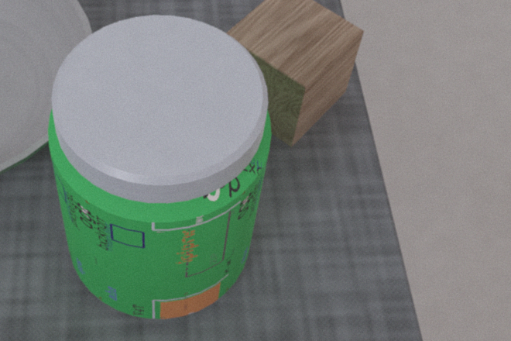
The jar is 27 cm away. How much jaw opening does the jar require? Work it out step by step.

Distance from the camera = 27.0 cm (from the question)
Edges: (53, 167), (265, 167)
Size in the image = 265 - 53 = 212 px
Focal length ≈ 790 px
Actual size = distance from the camera × size in the image / focal length = 27.0 × 212 / 790 = 7.2 cm
